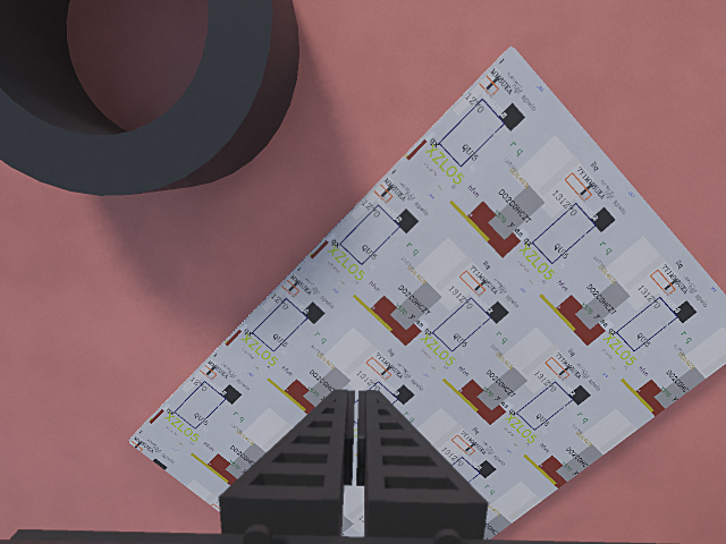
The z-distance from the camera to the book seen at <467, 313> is 187 millimetres.
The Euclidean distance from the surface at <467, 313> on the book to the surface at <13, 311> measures 215 millimetres.
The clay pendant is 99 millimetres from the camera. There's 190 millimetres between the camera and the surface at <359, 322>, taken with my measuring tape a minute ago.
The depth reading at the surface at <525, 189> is 174 millimetres.
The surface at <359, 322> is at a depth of 190 millimetres.
